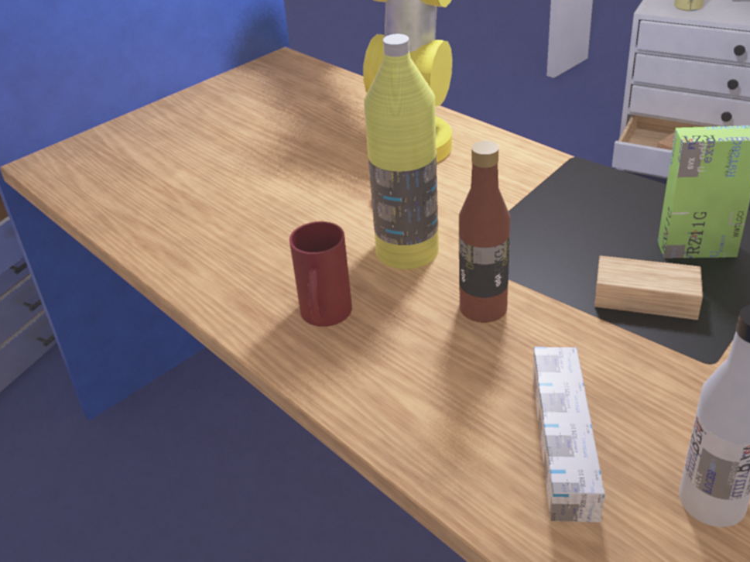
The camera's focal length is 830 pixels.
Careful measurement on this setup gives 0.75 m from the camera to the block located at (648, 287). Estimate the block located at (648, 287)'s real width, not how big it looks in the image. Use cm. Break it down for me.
Distance ≈ 75.0 cm (from the question)
Edge pixels: (646, 313), (652, 261)
Size in the image = √((652 − 646)² + (313 − 261)²) = 52 px
Real size = distance × size in the image ÷ focal length = 75.0 × 52 ÷ 830 = 4.7 cm
